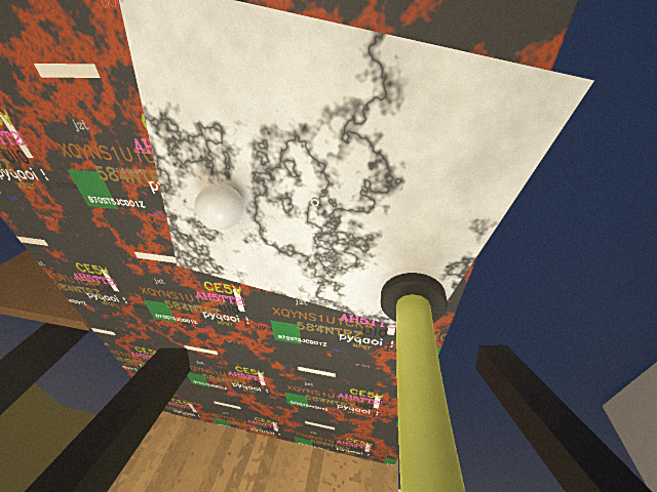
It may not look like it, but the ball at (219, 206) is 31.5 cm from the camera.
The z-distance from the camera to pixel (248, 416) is 80.3 cm.
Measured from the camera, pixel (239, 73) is 27.5 cm away.
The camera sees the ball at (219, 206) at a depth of 31.5 cm.
